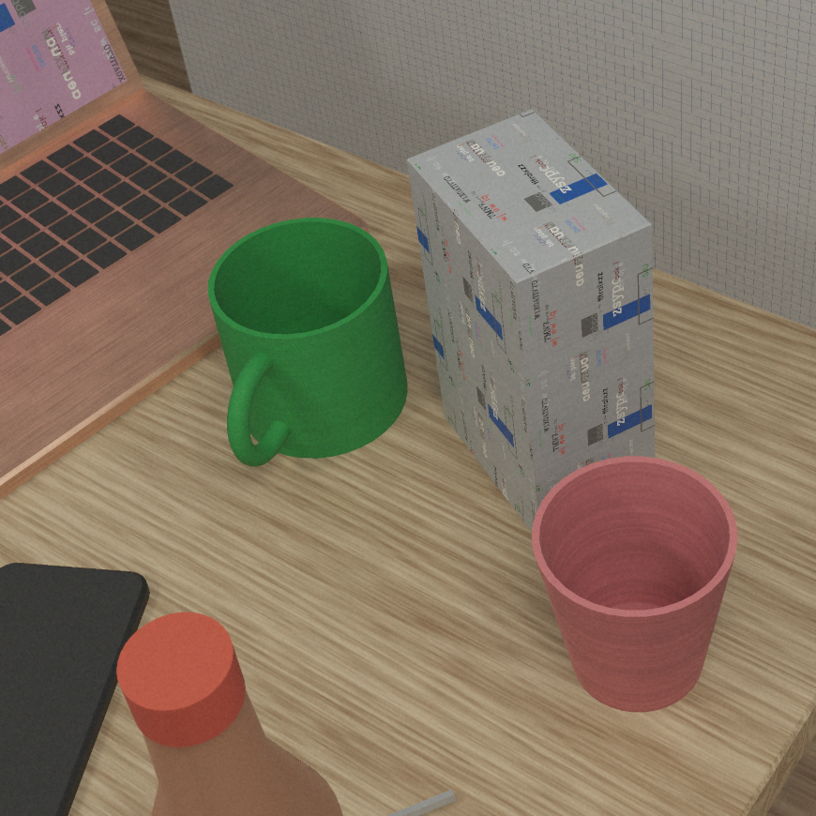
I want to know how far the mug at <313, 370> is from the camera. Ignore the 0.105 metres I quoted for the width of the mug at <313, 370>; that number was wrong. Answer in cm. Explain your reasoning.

Real size ≈ 8.2 cm
Opposite edges: (223, 350), (397, 326)
Apparent size = √((397 − 223)² + (350 − 326)²) = 176 px
Focal length ≈ 1580 px
Distance from the camera = focal length × real size / apparent size = 1580 × 8.2 / 176 = 73.6 cm
